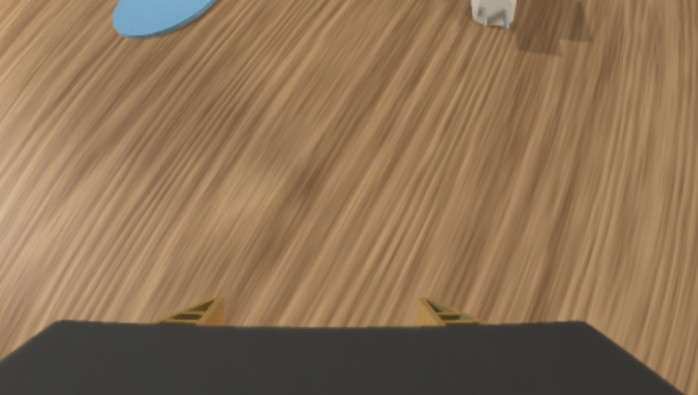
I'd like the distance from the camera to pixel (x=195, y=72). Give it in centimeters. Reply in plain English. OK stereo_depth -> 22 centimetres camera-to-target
It's 22 cm, as stated.
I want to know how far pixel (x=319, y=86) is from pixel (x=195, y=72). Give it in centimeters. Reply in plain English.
Straight line: 6.5 cm.
